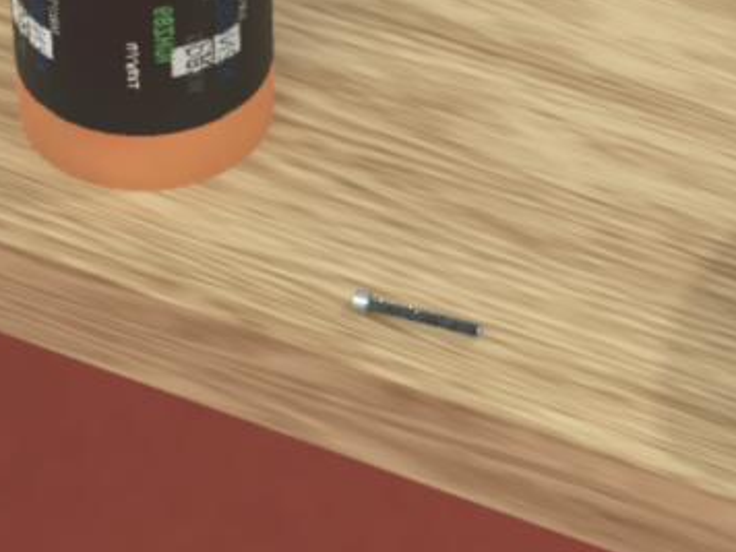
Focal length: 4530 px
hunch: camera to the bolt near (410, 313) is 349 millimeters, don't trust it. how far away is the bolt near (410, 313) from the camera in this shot 906 millimeters
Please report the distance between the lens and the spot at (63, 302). 932 millimeters
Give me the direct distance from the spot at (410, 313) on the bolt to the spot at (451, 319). 8 millimeters
